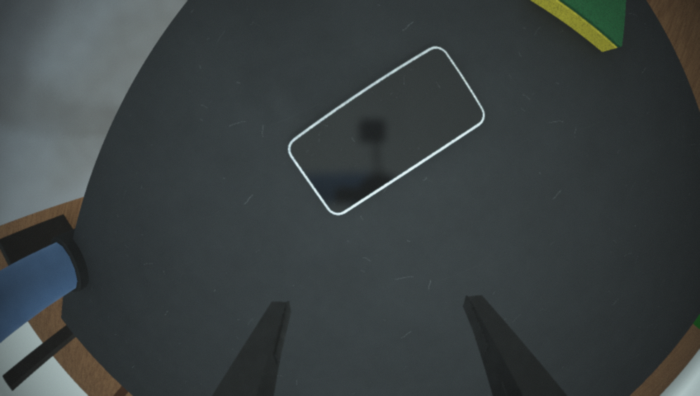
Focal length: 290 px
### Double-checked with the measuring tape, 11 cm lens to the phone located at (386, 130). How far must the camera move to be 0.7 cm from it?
It works out to 10.3 cm.

